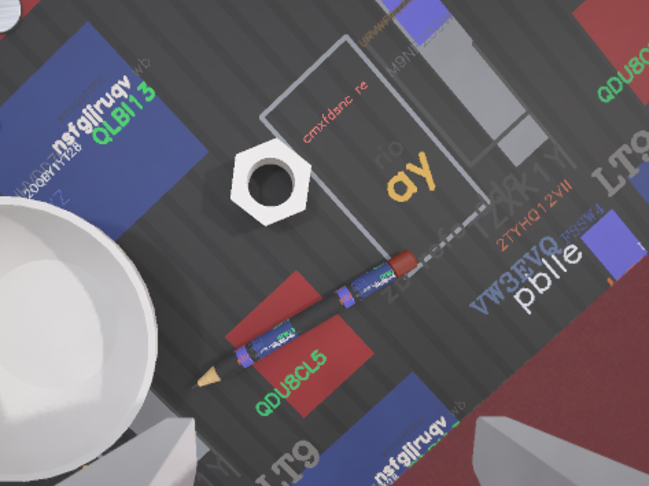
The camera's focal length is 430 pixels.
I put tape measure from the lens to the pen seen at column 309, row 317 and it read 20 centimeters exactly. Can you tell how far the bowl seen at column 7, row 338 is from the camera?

The depth is 18.7 centimeters.

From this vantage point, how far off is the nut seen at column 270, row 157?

18.8 centimeters from the camera.

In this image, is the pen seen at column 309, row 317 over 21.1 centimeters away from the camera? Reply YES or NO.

NO

